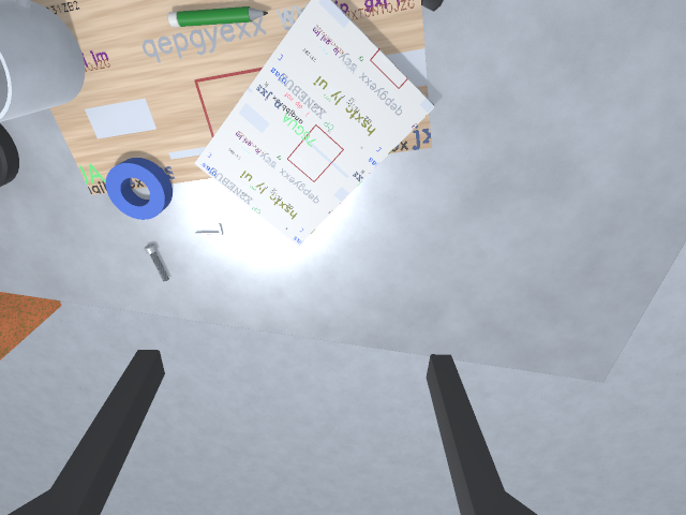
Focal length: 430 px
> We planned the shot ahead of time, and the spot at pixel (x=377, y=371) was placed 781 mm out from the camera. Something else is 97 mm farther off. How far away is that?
878 mm.
